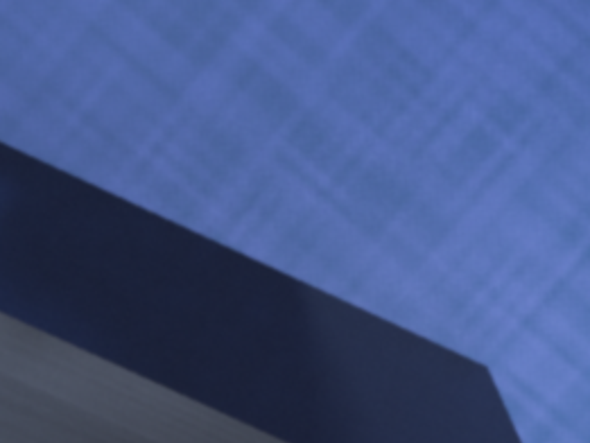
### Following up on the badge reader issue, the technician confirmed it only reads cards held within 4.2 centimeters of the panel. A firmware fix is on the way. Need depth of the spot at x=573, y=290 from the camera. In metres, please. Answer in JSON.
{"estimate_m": 0.204}

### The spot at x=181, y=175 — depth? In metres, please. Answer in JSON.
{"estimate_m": 0.2}

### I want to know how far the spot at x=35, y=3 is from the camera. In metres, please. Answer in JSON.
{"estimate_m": 0.195}

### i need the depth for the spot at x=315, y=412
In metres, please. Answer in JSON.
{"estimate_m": 0.151}

